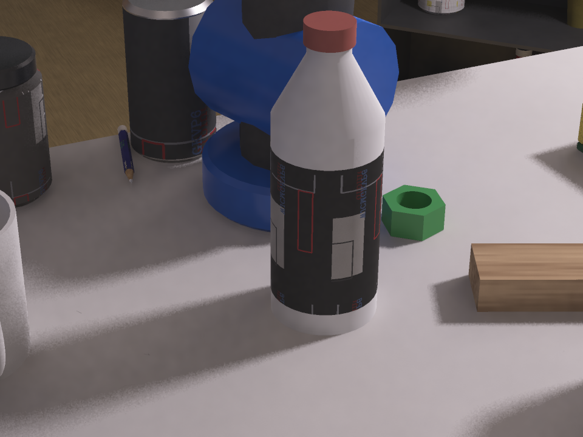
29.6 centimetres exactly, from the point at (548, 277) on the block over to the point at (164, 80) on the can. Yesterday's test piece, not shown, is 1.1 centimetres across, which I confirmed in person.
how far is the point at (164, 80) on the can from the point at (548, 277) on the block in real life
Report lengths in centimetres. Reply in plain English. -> The direct distance between the point at (548, 277) on the block and the point at (164, 80) on the can works out to 29.6 centimetres.
